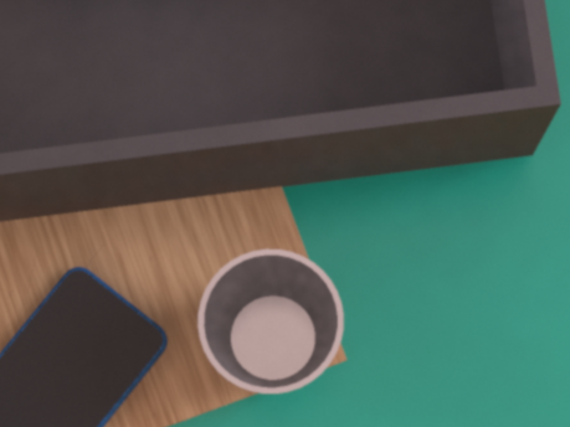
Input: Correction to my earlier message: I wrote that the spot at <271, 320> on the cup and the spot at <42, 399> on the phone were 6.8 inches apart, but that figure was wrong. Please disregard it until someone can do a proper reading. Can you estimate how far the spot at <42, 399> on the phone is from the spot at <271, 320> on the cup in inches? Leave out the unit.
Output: 5.1
